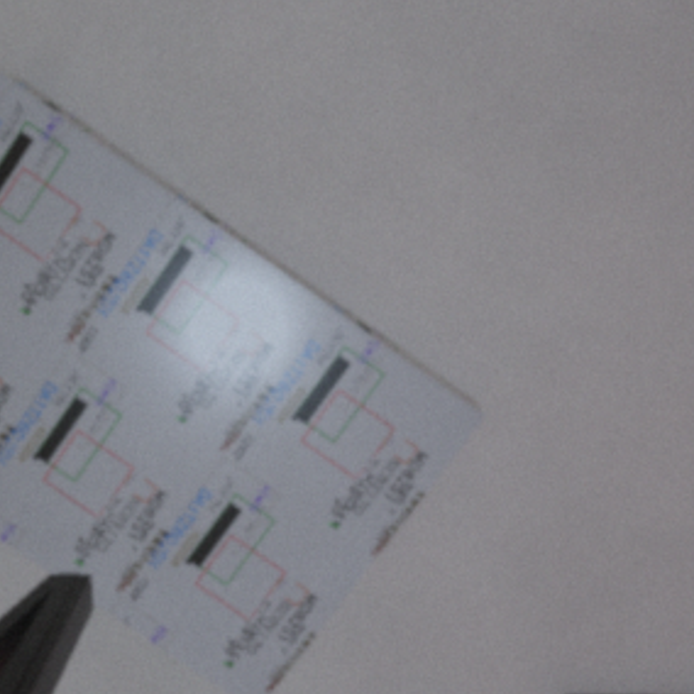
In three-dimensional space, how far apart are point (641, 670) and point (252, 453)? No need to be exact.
16 cm.
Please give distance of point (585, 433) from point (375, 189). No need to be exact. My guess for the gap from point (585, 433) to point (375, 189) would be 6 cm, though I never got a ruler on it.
11 cm.
